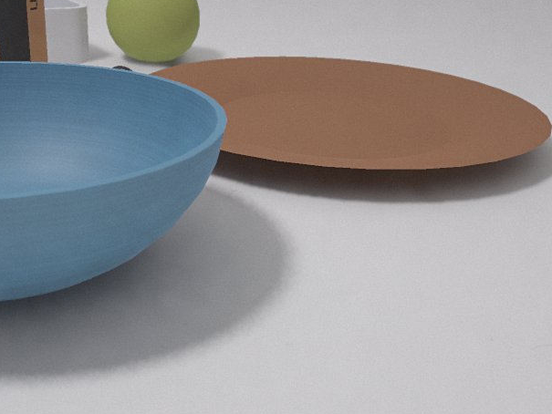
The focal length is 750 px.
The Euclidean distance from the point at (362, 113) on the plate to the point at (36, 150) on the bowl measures 20.6 cm.
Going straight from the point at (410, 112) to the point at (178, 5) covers 18.9 cm.
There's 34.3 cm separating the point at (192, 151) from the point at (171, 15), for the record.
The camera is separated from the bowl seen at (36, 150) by 31.5 cm.
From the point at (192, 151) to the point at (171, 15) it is 34.3 cm.
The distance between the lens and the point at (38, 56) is 39.2 cm.
